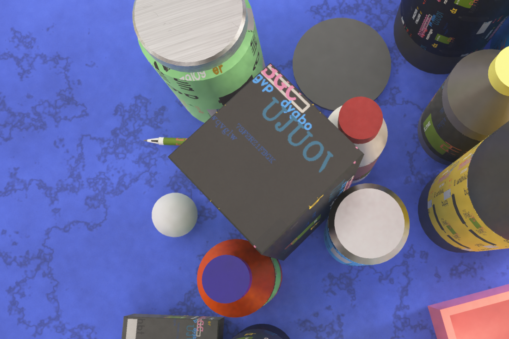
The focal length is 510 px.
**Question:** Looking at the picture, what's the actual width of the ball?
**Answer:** 0.037 meters.

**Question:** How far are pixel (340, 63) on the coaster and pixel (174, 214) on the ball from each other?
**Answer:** 0.208 meters.

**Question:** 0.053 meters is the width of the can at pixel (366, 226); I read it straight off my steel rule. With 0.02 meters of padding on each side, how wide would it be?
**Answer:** 0.093 meters.

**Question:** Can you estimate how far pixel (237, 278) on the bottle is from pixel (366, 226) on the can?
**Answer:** 0.087 meters.

